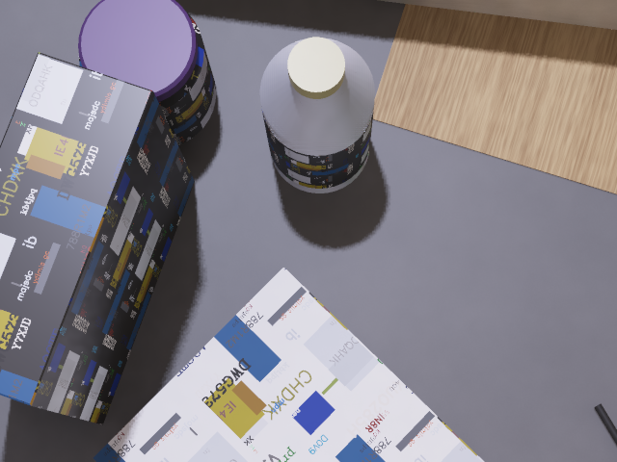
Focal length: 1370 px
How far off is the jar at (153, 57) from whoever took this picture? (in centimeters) Around 78.1 cm
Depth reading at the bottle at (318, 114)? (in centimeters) Around 73.9 cm
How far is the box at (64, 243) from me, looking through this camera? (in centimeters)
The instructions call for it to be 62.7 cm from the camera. Around 66.4 cm
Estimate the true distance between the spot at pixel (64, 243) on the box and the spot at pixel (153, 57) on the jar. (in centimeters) Around 16 cm
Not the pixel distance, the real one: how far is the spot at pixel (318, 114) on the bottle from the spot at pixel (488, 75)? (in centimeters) Around 18.9 cm
